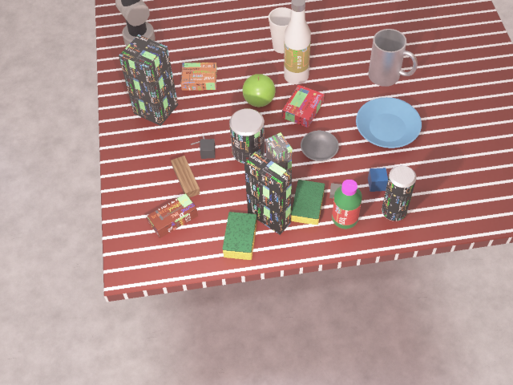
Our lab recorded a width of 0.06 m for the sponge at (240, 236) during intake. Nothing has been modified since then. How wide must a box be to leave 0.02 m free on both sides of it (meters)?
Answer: 0.1
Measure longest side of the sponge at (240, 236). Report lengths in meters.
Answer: 0.09
